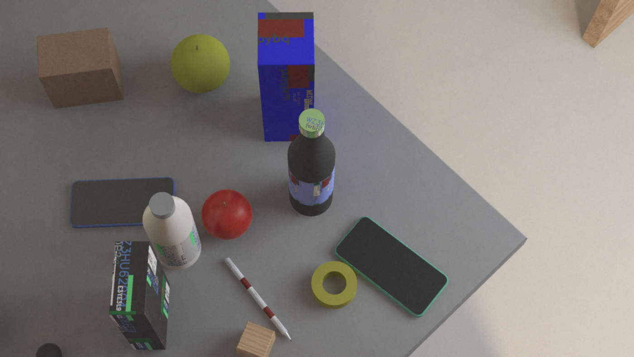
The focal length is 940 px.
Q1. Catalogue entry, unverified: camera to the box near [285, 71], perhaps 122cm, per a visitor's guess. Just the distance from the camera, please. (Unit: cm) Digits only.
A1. 114.6

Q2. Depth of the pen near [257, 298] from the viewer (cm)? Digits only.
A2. 122.6

